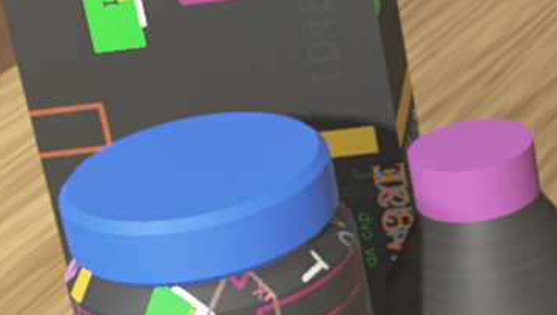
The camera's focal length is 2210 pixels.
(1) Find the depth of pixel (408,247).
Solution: Around 52.8 cm.
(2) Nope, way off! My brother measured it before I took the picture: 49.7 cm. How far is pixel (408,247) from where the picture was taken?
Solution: That's 49.7 cm.
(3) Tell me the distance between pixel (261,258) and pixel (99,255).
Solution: It comes to 3.2 cm.
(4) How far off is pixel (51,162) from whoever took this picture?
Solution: That's 52.9 cm.
